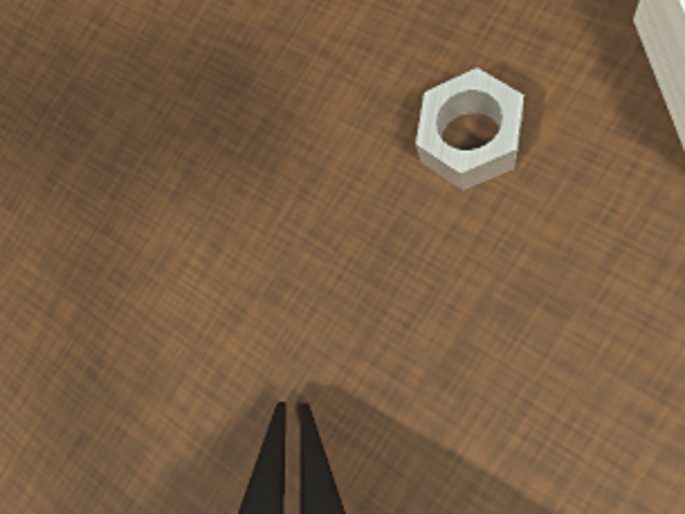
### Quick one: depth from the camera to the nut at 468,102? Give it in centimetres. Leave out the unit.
14.2

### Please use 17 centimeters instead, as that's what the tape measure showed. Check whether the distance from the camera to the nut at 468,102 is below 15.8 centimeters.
No

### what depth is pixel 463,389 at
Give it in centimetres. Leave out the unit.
15.9

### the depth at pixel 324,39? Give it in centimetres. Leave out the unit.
19.1

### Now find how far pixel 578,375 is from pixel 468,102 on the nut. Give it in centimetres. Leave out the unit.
7.1

